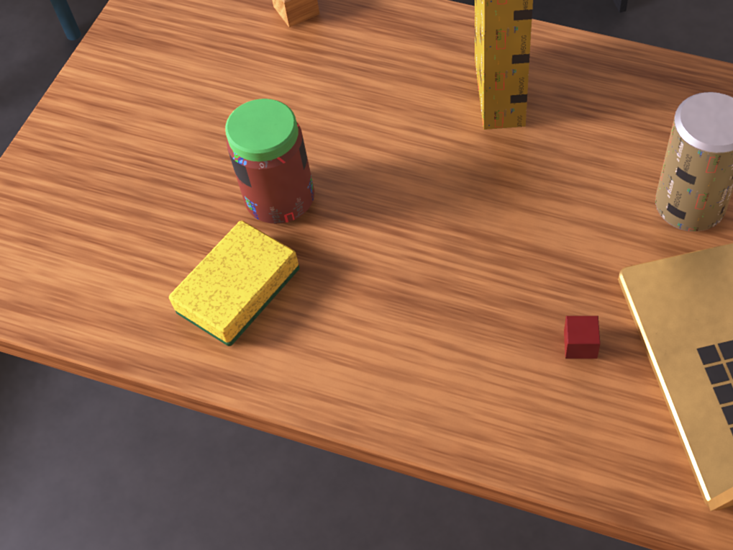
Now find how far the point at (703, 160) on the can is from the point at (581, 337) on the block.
17.9 cm.

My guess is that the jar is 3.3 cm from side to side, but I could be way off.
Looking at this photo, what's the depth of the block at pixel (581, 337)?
89.5 cm.

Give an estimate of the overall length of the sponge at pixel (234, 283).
10.3 cm.

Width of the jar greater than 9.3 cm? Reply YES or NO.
NO.

